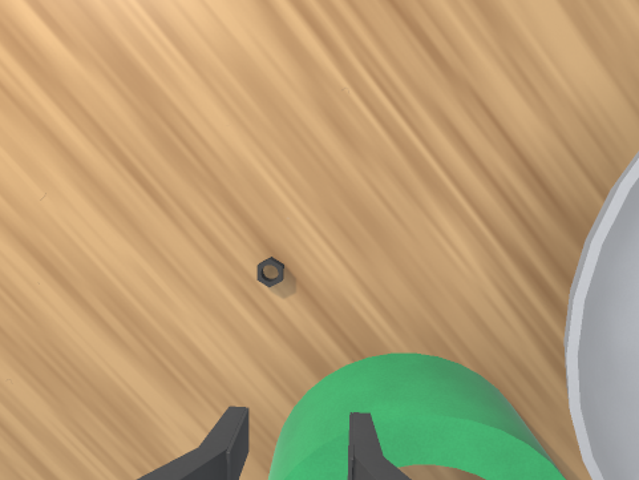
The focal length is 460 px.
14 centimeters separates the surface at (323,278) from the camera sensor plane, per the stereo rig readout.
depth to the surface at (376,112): 13.2 centimeters.
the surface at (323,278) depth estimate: 14 centimeters.
